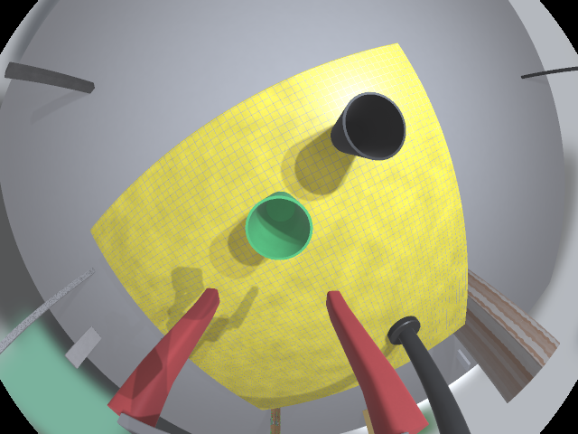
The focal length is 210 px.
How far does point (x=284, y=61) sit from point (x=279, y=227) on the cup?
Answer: about 1085 millimeters
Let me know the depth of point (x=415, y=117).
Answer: about 294 millimeters
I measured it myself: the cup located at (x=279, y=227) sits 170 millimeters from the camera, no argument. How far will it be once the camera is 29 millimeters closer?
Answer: 141 millimeters
